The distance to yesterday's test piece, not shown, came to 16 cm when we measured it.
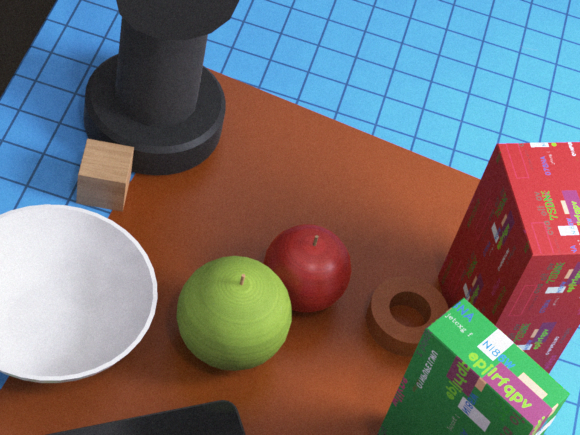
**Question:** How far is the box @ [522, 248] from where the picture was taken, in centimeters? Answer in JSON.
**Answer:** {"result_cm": 89.6}

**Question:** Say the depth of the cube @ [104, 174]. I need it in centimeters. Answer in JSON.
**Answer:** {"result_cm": 102.5}

